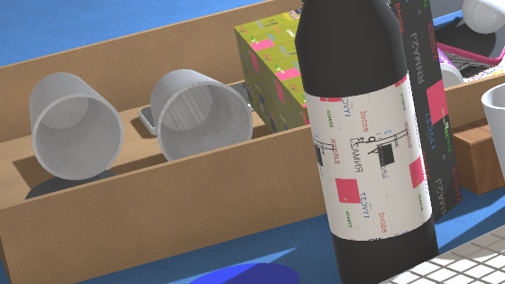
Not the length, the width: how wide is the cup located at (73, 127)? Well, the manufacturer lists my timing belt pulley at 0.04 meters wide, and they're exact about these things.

Roughly 0.09 meters

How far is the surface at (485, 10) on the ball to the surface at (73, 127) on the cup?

Roughly 0.38 meters

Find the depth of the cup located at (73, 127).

Roughly 1.72 meters

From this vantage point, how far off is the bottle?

Roughly 1.38 meters

